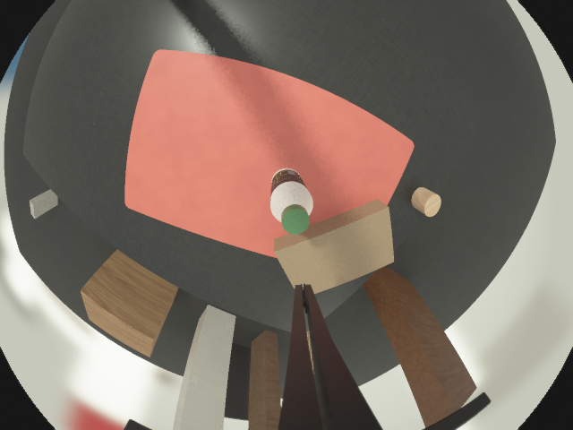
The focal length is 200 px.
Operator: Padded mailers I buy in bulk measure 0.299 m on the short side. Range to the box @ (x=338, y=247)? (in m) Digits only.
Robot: 0.356
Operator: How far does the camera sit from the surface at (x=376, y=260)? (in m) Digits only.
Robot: 0.378
